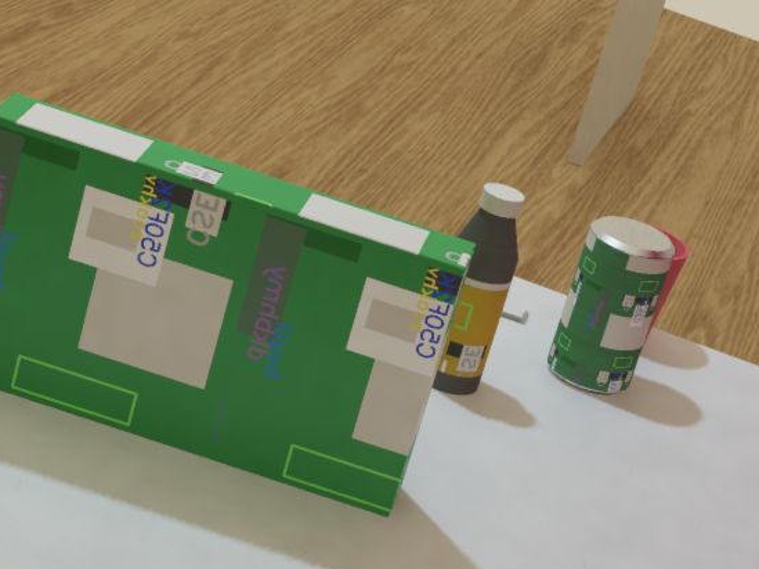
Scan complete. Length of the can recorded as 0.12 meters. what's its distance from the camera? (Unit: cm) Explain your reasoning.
True span ≈ 12.0 cm, as given
Edge pixels: (582, 389), (638, 222)
Span in the image = sqrt((638 - 582)^2 + (389 - 222)^2) = 176 px
Focal length ≈ 2550 px
Depth = focal length * true span / span in the image = 2550 * 12.0 / 176 = 173.9 cm
